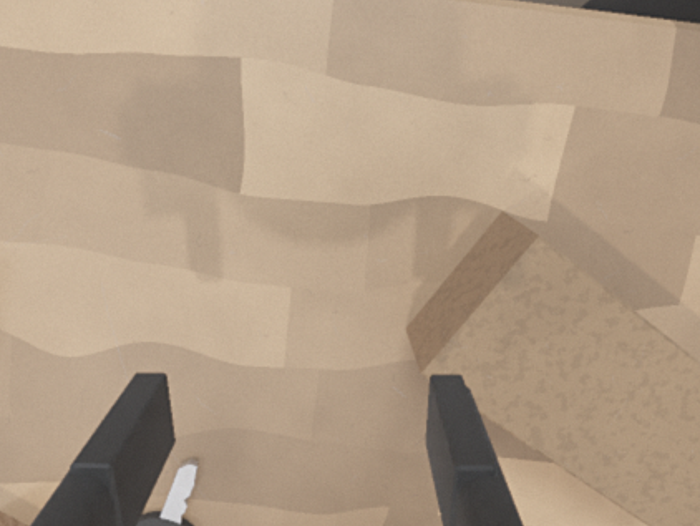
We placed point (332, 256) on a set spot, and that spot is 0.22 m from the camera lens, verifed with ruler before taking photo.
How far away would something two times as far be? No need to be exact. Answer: 0.44 m.
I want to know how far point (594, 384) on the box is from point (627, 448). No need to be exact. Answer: About 0.03 m.
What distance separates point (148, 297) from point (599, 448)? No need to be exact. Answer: About 0.18 m.
